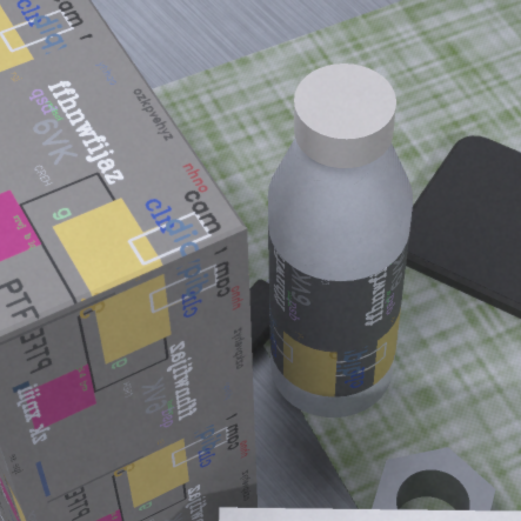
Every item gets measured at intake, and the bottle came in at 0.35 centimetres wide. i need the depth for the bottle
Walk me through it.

0.35 centimetres can't be right, so I'll go by the picture.
Actual size ~ 4.5 cm
Endpoints: (268, 240), (408, 240)
Size in the image = 408 - 268 = 140 px
Focal length ~ 1400 px
Depth = focal length * actual size / size in the image = 1400 * 4.5 / 140 = 45.0 cm
